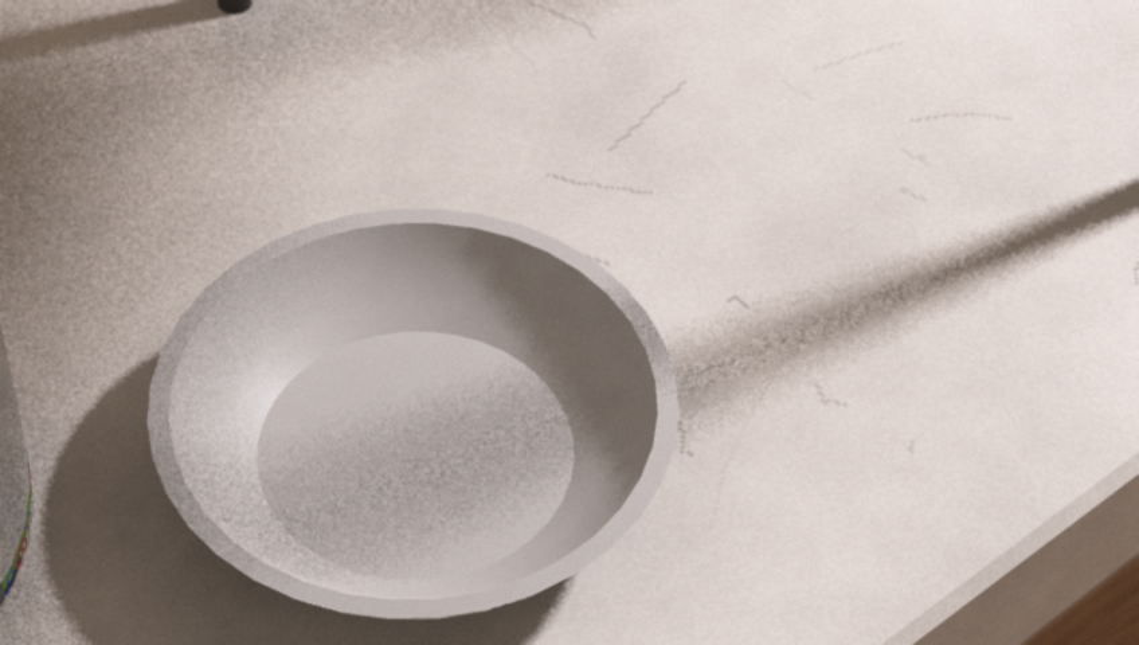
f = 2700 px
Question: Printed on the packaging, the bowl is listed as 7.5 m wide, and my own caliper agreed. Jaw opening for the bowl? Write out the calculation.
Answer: 7.5 m can't be right, so I'll go by the picture.
Distance: about 38.2 cm
Edges: (148, 413), (678, 413)
Apparent size = 678 - 148 = 530 px
Actual size = distance * apparent size / focal length = 38.2 * 530 / 2700 = 7.5 cm
